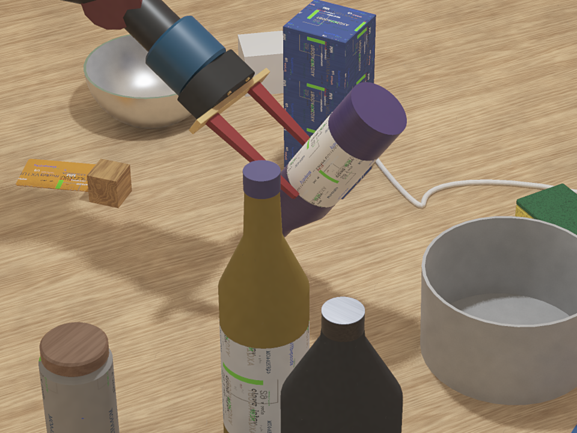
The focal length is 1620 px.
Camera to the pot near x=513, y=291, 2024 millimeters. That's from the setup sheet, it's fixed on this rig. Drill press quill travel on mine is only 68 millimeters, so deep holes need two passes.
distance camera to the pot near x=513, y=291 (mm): 2024
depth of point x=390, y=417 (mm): 1420
